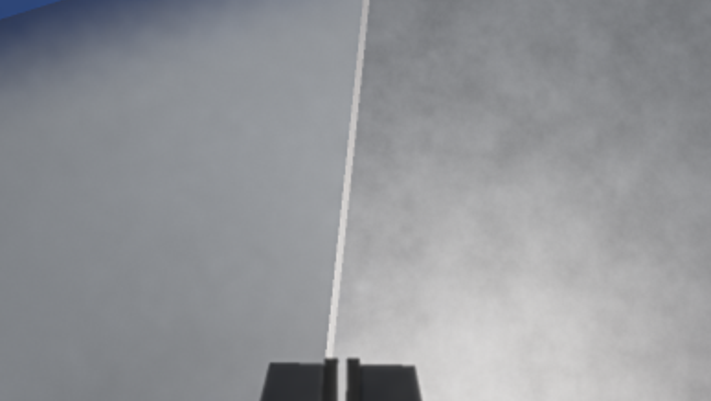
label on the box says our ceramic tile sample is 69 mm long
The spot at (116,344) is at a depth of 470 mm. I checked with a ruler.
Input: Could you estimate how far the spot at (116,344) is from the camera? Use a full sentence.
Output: The depth at the spot at (116,344) is 470 mm.
